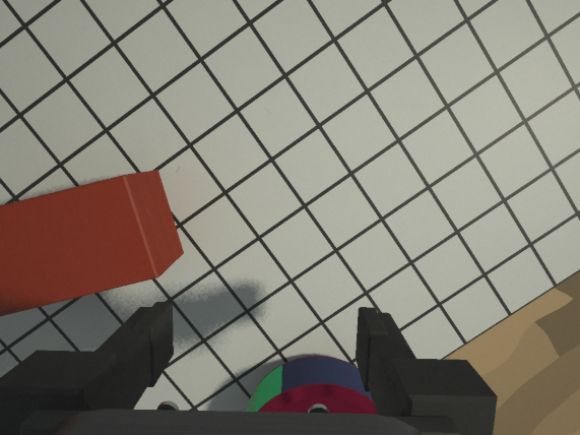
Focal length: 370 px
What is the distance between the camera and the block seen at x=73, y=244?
16.6 cm
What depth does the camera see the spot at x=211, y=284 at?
21.4 cm
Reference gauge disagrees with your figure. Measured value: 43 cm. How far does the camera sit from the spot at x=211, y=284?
43 cm
